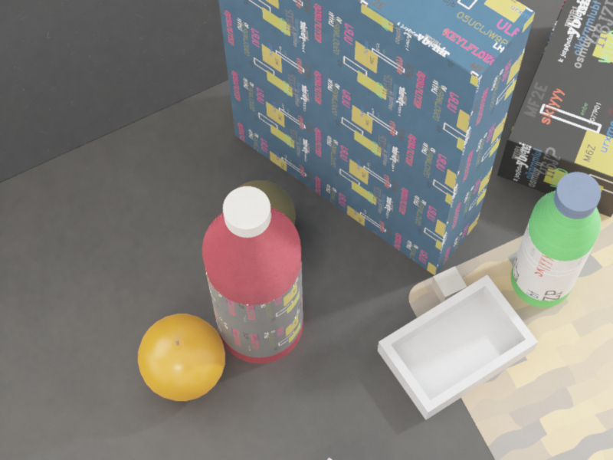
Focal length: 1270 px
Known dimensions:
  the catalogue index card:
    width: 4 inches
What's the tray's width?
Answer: 3 inches
